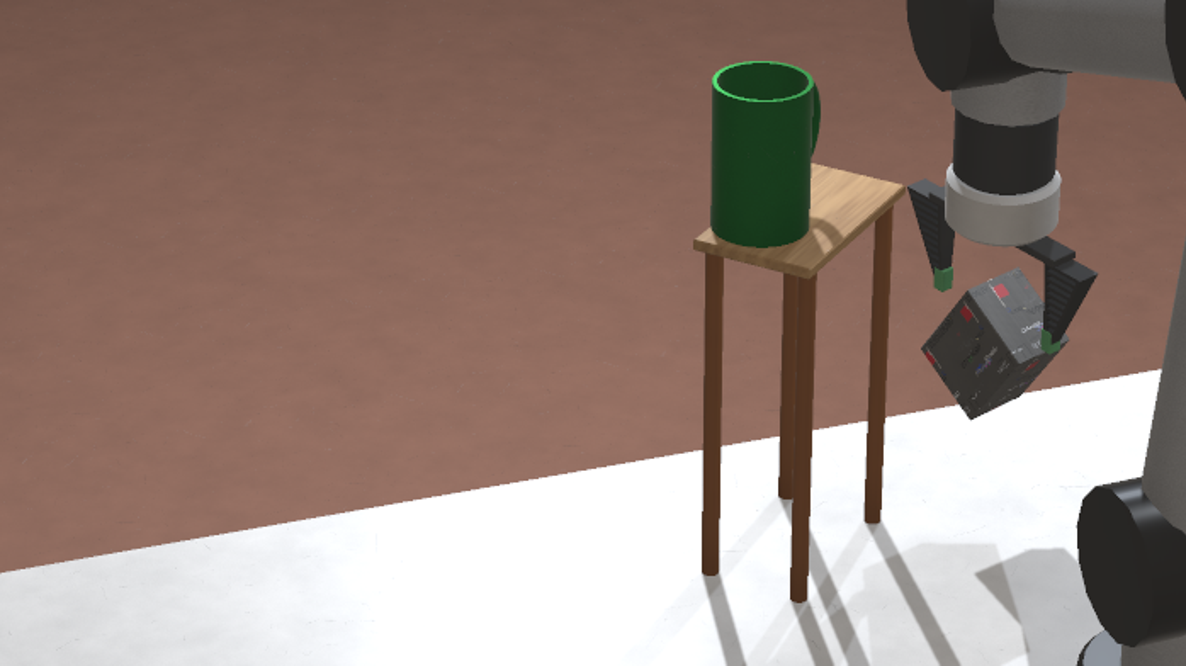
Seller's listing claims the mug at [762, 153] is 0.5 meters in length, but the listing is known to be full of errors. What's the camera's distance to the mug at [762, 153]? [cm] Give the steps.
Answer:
Real size ≈ 12.2 cm
Edges: (763, 247), (767, 62)
Apparent size = √((767 - 763)² + (247 - 62)²) = 185 px
Focal length ≈ 3210 px
Distance from the camera = focal length × real size / apparent size = 3210 × 12.2 / 185 = 211.7 cm
